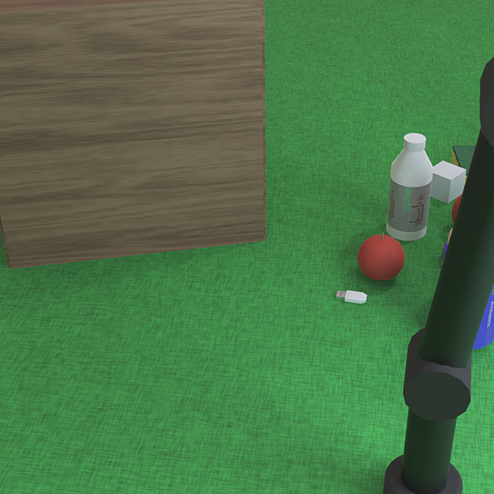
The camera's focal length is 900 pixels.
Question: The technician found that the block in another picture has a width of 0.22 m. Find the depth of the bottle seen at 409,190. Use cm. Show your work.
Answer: Physical size ≈ 5.7 cm
Edge pixels: (390, 184), (431, 189)
Apparent size = sqrt((431 - 390)^2 + (189 - 184)^2) = 41 px
Distance = focal length * physical size / apparent size = 900 * 5.7 / 41 = 125.1 cm
